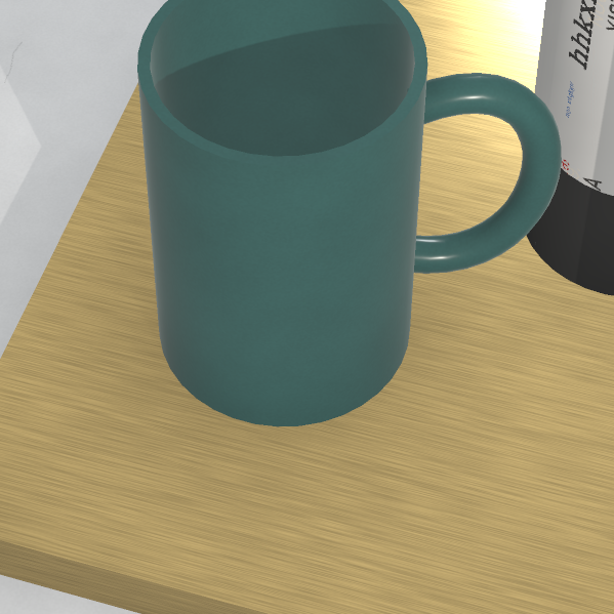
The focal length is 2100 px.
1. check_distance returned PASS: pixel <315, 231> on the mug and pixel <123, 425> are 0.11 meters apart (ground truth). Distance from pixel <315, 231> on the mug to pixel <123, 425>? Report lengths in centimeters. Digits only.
11
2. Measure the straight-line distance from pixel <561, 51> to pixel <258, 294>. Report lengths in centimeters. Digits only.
11.8
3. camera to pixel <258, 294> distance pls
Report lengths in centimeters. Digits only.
60.4
